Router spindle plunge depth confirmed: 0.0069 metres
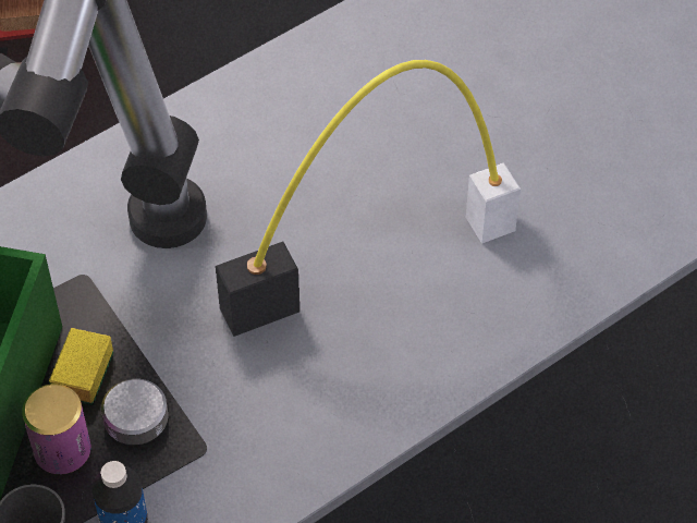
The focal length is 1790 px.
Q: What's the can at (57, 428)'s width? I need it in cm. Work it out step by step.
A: Distance from the camera ≈ 224.6 cm
Edges: (28, 436), (85, 422)
Size in the image = sqrt((85 - 28)^2 + (436 - 422)^2) = 59 px
Real size = distance from the camera * size in the image / focal length = 224.6 * 59 / 1790 = 7.4 cm
